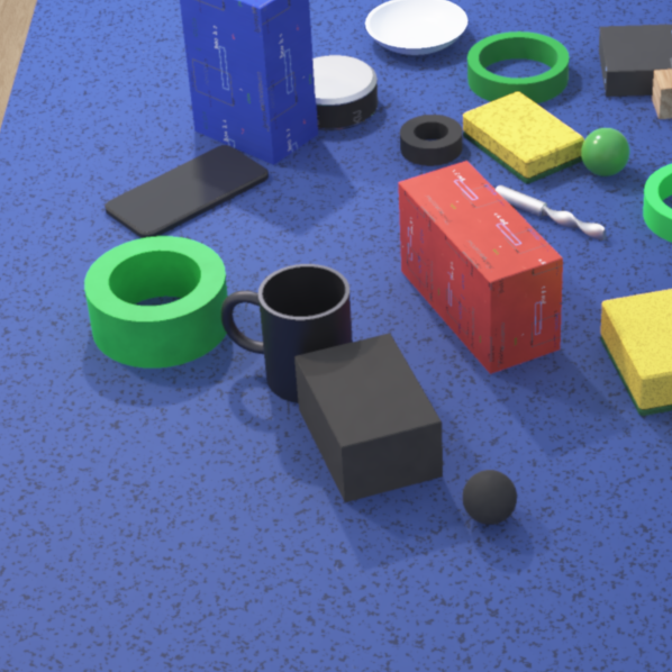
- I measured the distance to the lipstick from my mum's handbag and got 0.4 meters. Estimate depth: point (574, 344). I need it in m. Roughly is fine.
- Point (574, 344) sits about 1.6 meters away.
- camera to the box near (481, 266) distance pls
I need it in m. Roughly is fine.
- Somewhere near 1.5 meters.
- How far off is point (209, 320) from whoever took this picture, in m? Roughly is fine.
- Looks like 1.6 meters.
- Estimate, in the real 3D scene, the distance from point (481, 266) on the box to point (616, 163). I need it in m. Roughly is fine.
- My estimate is 0.3 meters.
